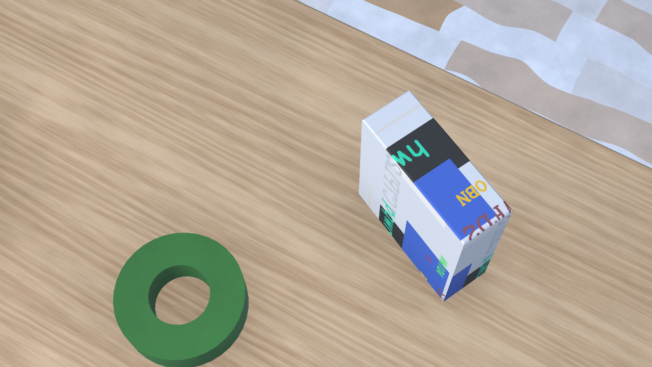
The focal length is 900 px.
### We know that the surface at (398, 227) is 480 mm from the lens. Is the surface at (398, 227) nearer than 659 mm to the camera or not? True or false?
True.

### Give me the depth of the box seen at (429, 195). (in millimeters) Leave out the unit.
413

